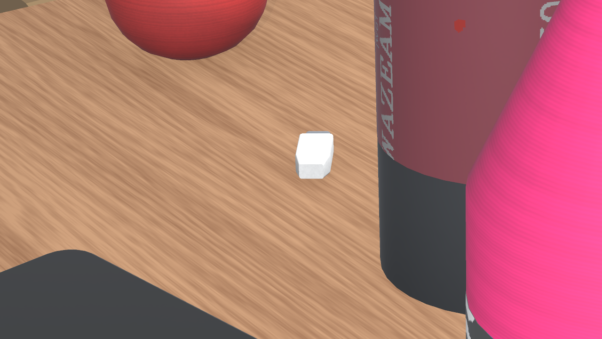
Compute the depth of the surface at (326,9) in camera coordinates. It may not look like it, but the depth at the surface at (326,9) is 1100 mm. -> 1100 mm.
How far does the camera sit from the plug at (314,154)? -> 921 mm.
